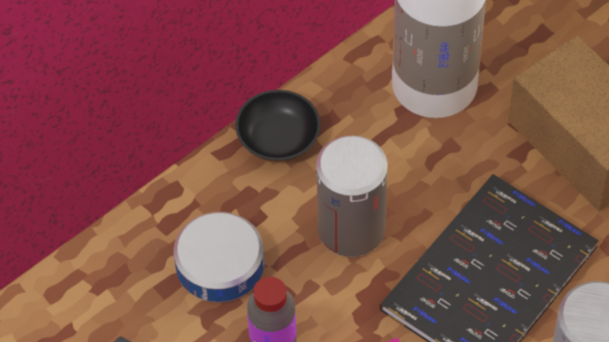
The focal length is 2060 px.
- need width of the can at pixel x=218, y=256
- 8 centimeters.
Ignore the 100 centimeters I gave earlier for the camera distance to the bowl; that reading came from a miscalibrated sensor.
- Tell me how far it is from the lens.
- 207 centimeters.
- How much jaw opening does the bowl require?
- 8 centimeters.
